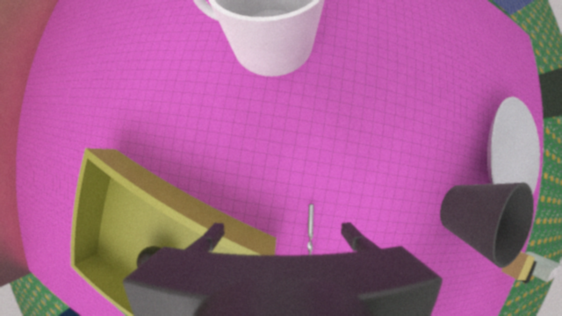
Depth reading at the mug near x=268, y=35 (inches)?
5
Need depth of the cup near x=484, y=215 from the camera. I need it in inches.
5
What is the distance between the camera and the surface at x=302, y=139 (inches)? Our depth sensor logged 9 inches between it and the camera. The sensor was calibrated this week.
9
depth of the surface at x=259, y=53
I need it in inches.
7
